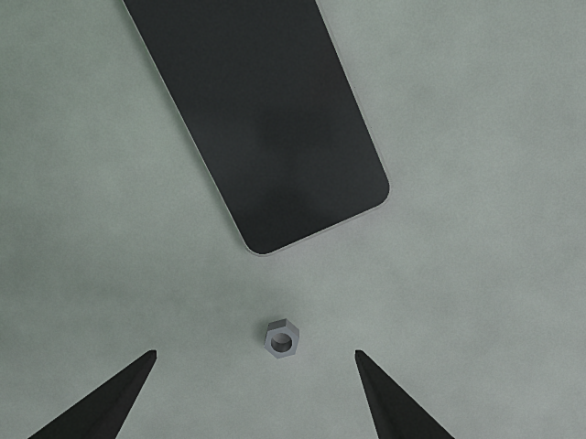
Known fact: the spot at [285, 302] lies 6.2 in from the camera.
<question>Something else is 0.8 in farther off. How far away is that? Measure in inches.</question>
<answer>Going by the figure you gave, it's 7 in.</answer>
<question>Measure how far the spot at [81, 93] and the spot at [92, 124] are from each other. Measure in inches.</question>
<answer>I get 0.4 in.</answer>
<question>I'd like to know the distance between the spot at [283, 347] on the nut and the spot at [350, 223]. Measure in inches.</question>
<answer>Straight line: 2.3 in.</answer>
